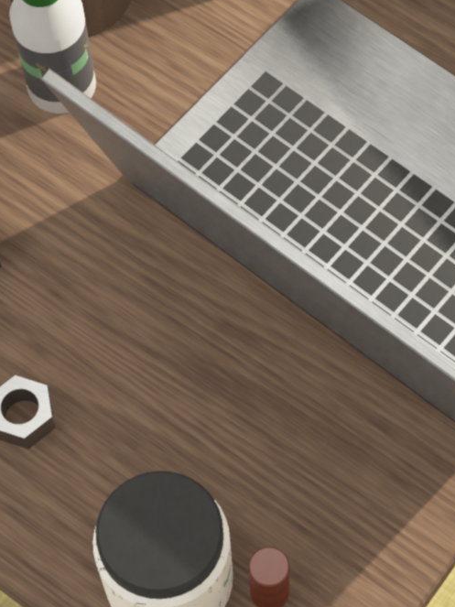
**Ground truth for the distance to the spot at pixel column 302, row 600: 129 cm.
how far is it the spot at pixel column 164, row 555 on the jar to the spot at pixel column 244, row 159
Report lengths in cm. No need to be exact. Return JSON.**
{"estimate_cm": 40}

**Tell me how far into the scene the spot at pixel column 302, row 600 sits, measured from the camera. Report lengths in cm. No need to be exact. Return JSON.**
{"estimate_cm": 129}

